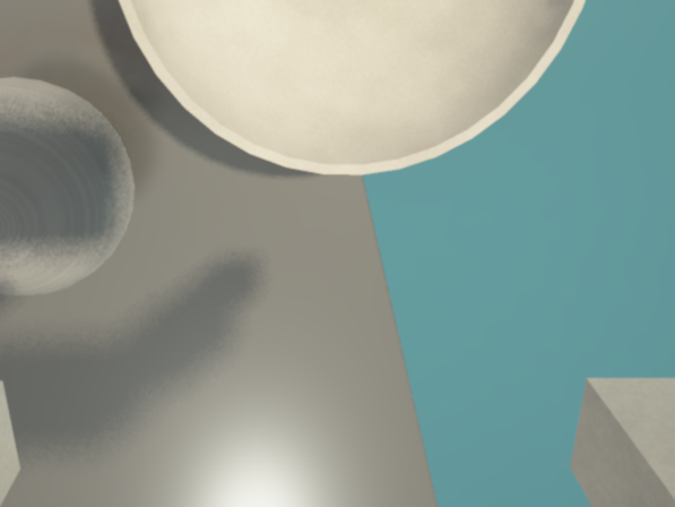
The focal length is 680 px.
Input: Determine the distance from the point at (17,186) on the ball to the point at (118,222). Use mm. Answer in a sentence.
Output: The direct distance between the point at (17,186) on the ball and the point at (118,222) works out to 33 mm.
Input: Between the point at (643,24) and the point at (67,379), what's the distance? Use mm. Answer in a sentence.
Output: The segment joining the point at (643,24) and the point at (67,379) has a length of 253 mm.
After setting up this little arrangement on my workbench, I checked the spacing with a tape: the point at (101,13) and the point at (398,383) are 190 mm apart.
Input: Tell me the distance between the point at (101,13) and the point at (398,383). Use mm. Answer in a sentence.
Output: Between the point at (101,13) and the point at (398,383), the distance is 190 mm.
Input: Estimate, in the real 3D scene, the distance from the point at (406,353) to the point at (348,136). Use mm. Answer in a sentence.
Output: Measured in 3D, the distance from the point at (406,353) to the point at (348,136) is 111 mm.
